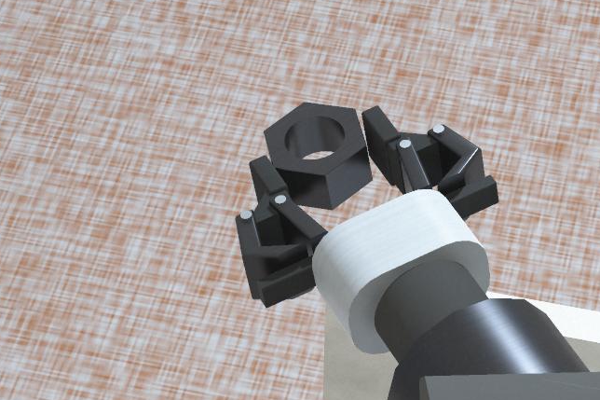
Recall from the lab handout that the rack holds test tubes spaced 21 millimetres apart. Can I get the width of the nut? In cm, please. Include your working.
Distance from the camera ≈ 101.4 cm
Edge pixels: (281, 176), (361, 132)
Apparent size = √((361 - 281)² + (176 - 132)²) = 91 px
Focal length ≈ 2530 px
True size = distance from the camera × apparent size / focal length = 101.4 × 91 / 2530 = 3.6 cm
